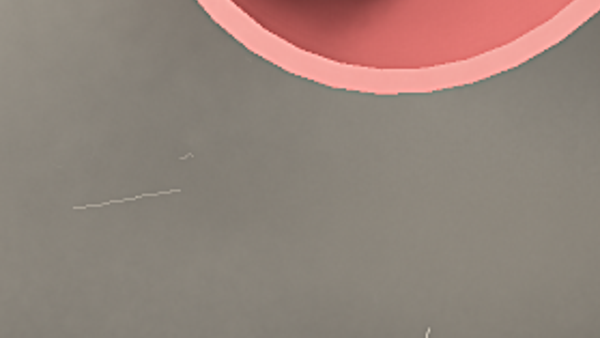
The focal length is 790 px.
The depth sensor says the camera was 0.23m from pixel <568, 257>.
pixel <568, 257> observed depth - 0.23m
